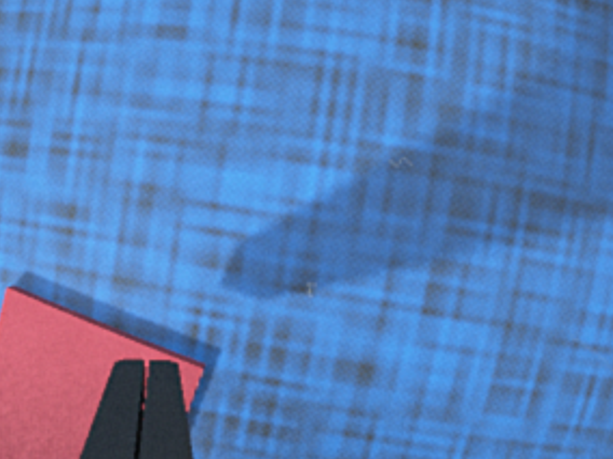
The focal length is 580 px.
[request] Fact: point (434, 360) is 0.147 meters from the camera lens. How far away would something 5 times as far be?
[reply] 0.735 meters.
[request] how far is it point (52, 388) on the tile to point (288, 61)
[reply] ~0.109 meters.
